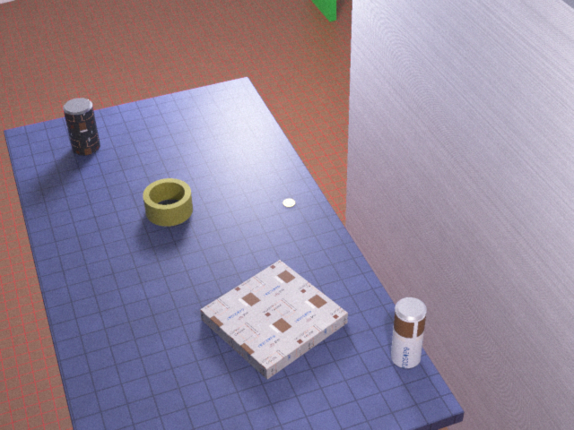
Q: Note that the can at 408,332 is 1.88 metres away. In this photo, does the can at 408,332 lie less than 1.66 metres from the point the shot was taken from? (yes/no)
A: No.
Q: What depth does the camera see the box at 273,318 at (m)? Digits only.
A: 2.04
